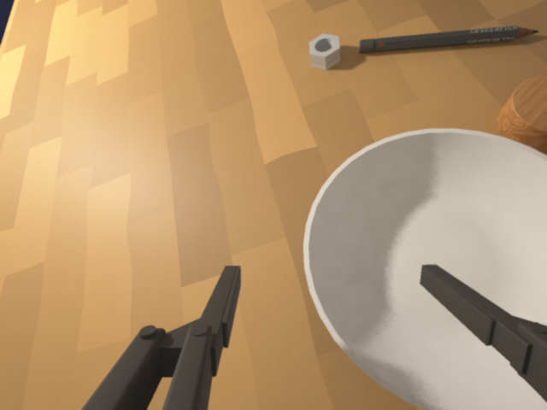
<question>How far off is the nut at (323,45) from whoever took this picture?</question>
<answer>0.252 m</answer>
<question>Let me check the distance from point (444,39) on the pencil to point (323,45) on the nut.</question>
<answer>0.097 m</answer>
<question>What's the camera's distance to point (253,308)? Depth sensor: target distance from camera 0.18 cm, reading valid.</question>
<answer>0.18 cm can't be right. It looks like about 0.185 m.</answer>
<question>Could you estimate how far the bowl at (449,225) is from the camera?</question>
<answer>0.171 m</answer>
